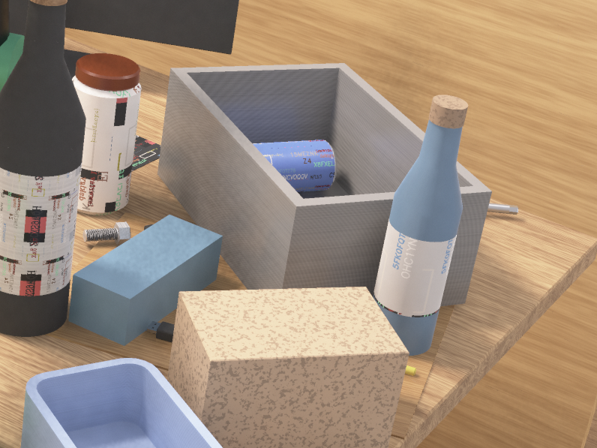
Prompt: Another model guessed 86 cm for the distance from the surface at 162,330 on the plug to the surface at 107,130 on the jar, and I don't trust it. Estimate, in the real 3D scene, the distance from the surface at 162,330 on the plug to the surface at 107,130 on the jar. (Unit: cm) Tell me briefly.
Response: I'd say 23.8 centimetres.

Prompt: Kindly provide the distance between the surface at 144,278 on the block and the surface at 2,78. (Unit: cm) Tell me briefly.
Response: Somewhere around 31.3 centimetres.

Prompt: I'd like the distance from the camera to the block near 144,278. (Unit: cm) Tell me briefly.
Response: 124.9 centimetres or so.

